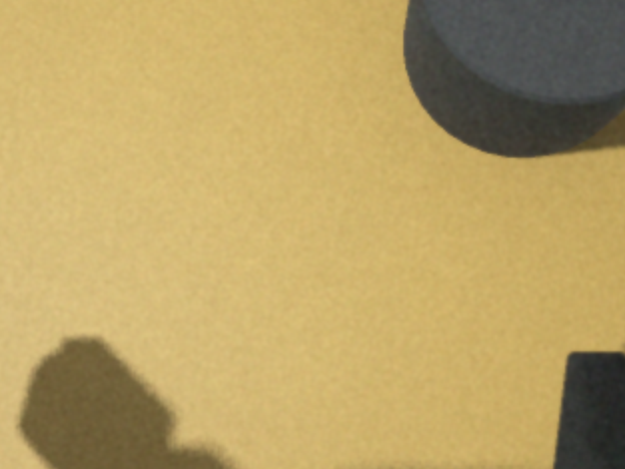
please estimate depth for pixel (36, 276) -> roughly 0.145 meters
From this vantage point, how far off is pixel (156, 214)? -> roughly 0.145 meters
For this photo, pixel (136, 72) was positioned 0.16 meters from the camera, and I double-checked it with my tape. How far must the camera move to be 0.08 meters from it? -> 0.08 meters
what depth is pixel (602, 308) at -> roughly 0.151 meters
